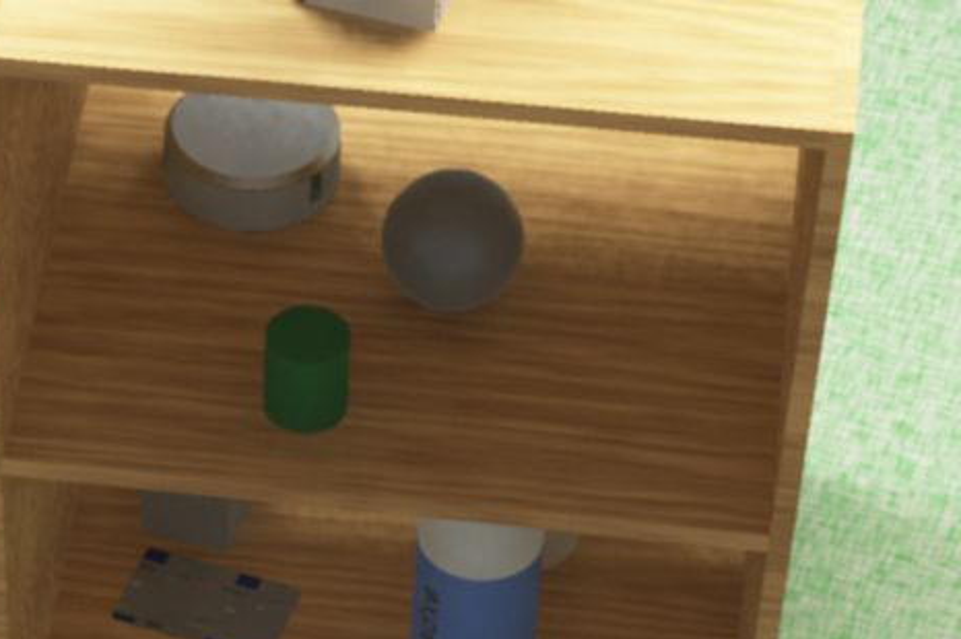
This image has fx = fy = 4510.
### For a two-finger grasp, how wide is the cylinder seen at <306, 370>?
4 cm

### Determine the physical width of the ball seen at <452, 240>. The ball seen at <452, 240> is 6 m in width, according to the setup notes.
That 6 m doesn't fit this picture. I'd estimate 6 cm.

